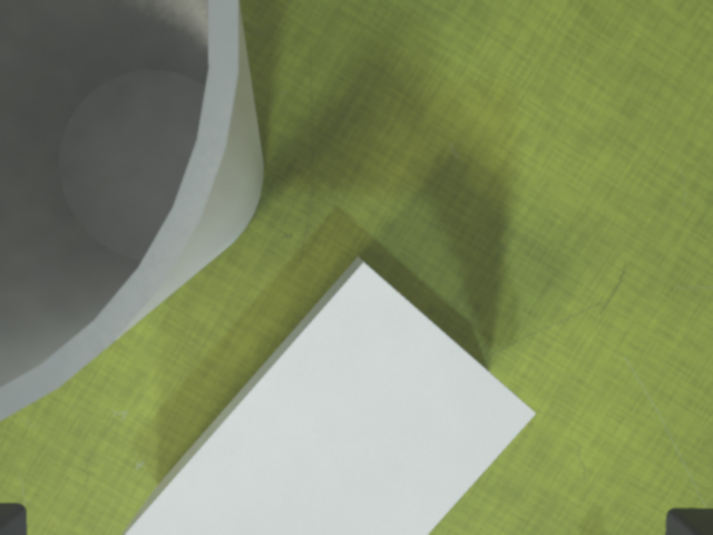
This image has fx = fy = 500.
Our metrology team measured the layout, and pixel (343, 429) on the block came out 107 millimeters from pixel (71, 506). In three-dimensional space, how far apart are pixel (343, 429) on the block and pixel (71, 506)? According to the information above, 107 millimeters.
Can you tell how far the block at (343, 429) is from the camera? The depth is 126 millimeters.
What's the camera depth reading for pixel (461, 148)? The depth is 163 millimeters.
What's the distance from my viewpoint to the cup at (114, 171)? The camera is 156 millimeters from the cup at (114, 171).
